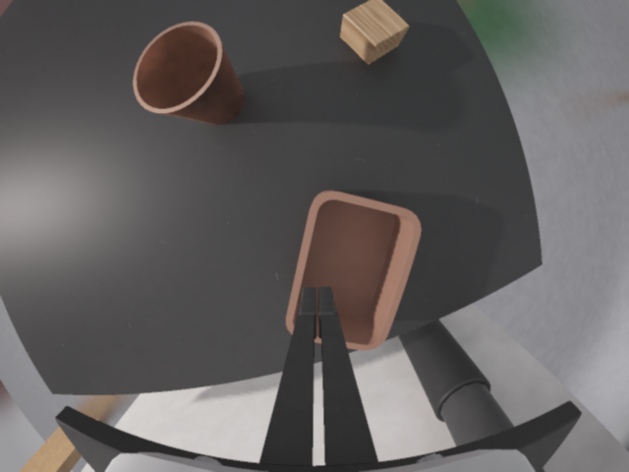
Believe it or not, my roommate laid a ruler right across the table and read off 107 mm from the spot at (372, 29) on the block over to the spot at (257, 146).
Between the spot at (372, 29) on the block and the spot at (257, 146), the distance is 107 mm.
